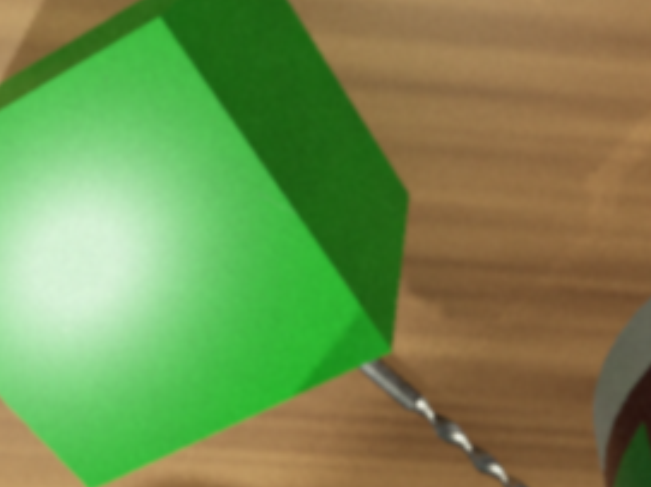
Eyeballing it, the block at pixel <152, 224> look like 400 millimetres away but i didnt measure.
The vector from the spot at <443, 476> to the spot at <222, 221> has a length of 87 millimetres.
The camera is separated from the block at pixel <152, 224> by 106 millimetres.
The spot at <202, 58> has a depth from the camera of 100 millimetres.
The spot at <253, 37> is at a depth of 116 millimetres.
